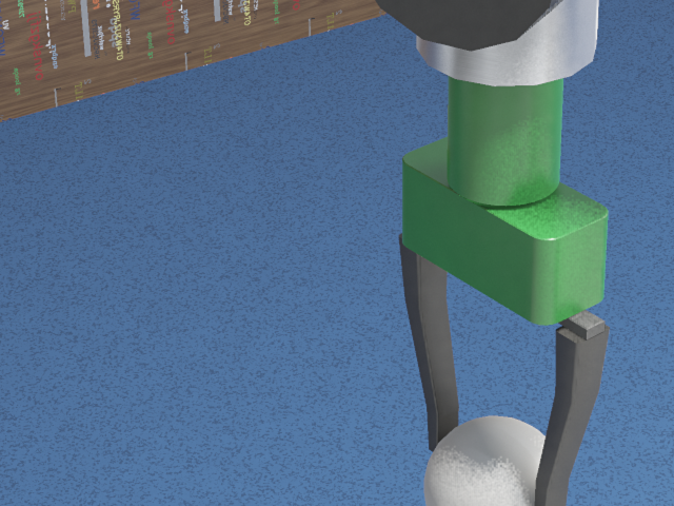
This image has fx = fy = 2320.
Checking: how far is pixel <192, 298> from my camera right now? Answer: Close to 333.2 cm.
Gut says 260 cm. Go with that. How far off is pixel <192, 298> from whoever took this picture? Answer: About 333.2 cm.
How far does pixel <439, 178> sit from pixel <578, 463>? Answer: 200.4 cm or so.
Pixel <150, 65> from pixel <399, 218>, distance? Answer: It's about 63.9 cm.
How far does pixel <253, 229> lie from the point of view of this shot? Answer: Roughly 350.1 cm from the viewpoint.
